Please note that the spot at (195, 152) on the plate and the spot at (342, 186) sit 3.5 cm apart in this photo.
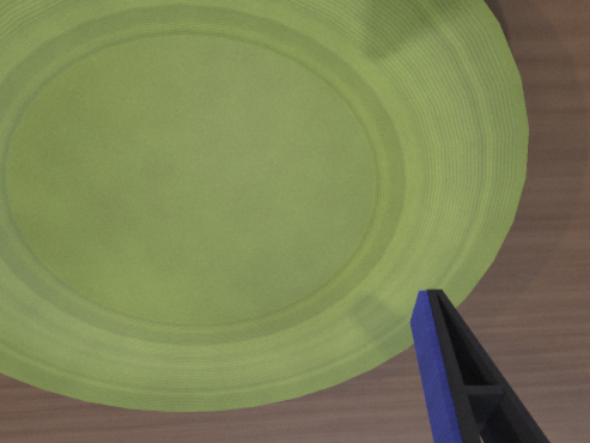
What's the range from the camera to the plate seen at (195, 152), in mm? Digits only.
119

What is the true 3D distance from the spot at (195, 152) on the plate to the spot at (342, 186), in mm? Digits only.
35

